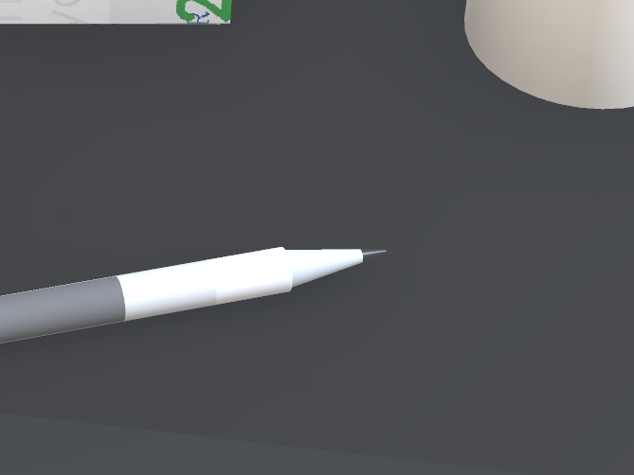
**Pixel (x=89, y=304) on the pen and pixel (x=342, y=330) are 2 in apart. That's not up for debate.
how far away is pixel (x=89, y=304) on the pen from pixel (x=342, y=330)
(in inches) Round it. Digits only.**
2

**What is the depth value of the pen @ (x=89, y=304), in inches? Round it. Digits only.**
23

